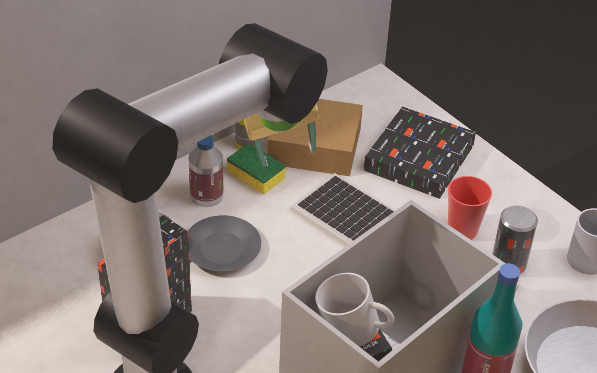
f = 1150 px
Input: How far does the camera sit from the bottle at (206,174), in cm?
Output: About 213 cm.
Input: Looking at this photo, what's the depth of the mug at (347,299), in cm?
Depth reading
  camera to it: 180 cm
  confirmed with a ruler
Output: It's 180 cm.
